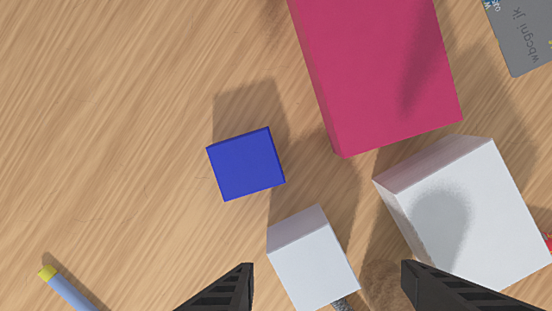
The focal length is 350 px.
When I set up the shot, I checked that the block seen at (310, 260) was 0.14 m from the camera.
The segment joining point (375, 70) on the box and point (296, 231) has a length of 0.074 m.
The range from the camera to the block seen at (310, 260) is 0.14 m.
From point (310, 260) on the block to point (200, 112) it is 0.083 m.
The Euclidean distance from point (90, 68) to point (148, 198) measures 0.066 m.
